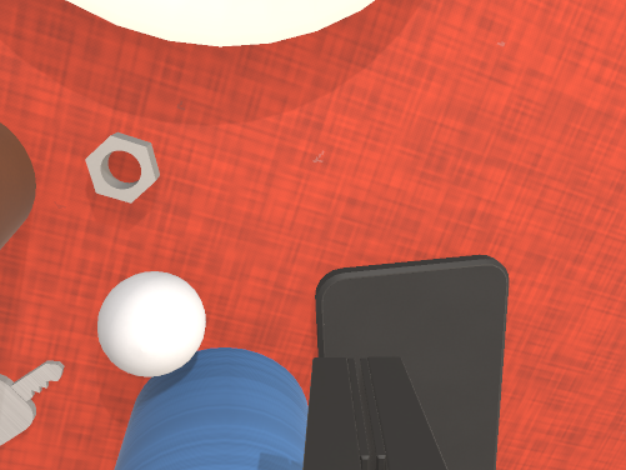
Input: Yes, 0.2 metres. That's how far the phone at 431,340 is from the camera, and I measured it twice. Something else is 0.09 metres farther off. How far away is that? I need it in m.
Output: 0.29 metres.
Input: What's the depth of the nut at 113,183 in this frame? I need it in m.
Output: 0.168 metres.
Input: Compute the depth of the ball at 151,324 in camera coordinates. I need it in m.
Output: 0.156 metres.
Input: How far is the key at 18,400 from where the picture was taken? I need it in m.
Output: 0.189 metres.
